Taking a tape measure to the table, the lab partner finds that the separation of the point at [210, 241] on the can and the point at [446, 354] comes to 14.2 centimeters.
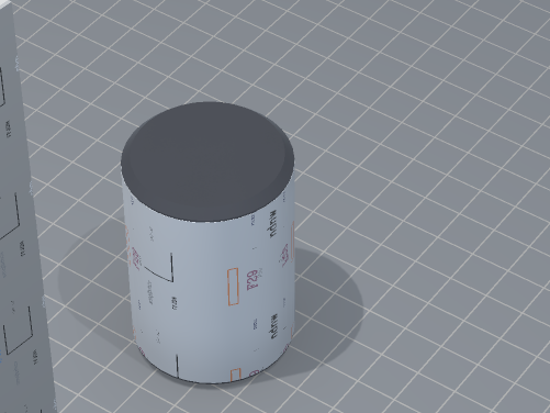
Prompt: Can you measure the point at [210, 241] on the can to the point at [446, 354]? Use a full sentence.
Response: A string stretched from the point at [210, 241] on the can to the point at [446, 354] would measure 14.2 centimeters.

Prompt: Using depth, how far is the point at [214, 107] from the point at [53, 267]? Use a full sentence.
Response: In the real scene, the point at [214, 107] and the point at [53, 267] are separated by 13.6 centimeters, point to point.

